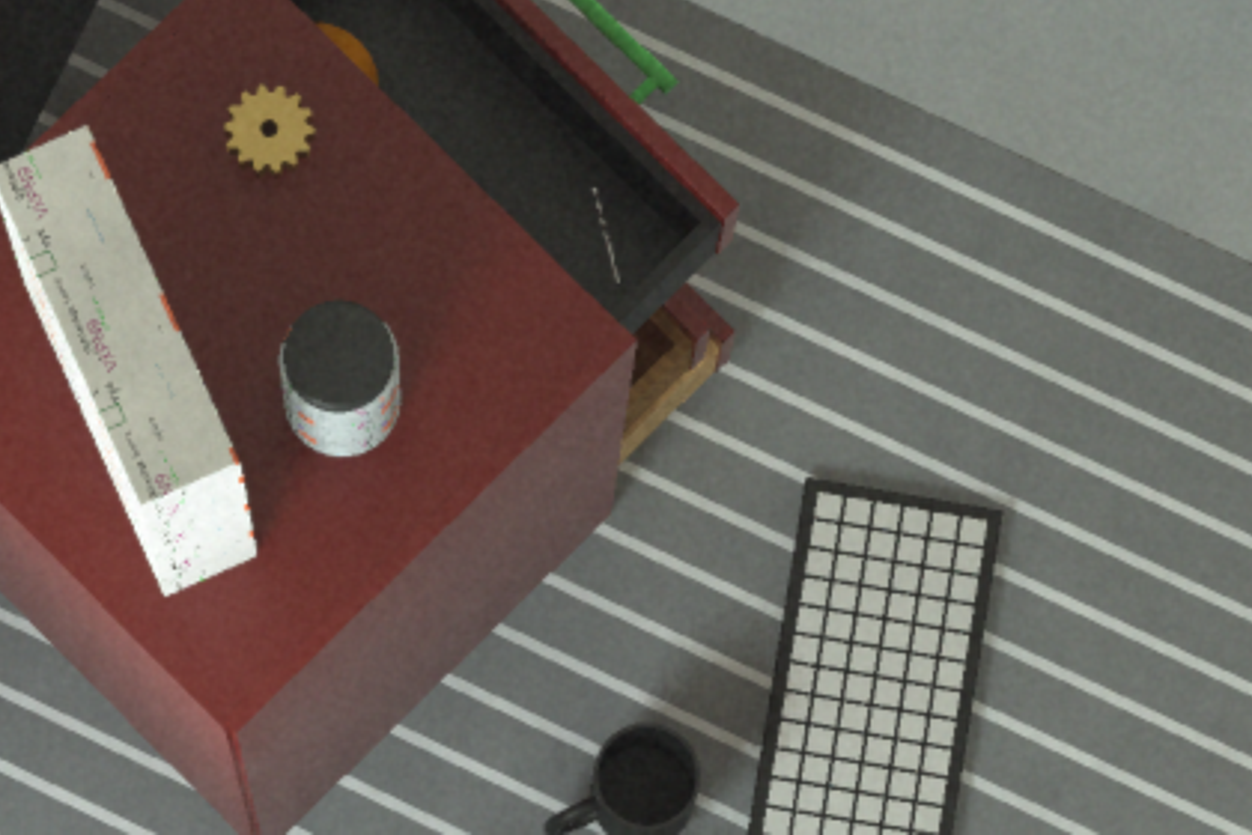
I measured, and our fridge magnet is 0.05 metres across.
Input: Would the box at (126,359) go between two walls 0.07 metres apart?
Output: Yes.
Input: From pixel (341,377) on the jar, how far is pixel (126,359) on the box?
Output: Approximately 0.19 metres.
